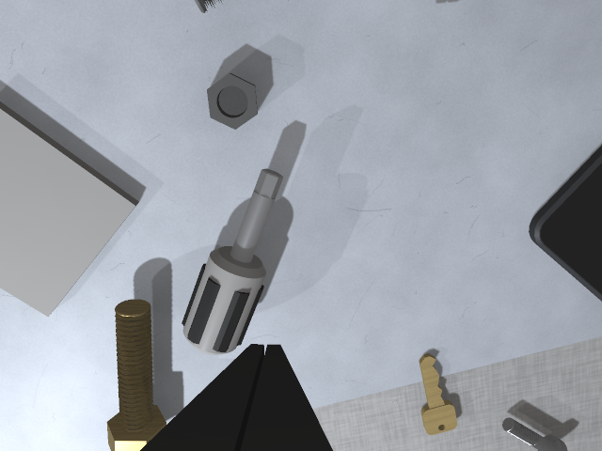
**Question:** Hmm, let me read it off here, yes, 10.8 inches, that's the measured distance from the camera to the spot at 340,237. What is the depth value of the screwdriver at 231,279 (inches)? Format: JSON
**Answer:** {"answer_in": 9.5}

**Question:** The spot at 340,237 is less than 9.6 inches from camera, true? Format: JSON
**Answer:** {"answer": false}

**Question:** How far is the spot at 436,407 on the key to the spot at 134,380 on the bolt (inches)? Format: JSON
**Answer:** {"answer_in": 7.7}

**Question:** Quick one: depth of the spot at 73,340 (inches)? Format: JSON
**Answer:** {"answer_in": 11.1}

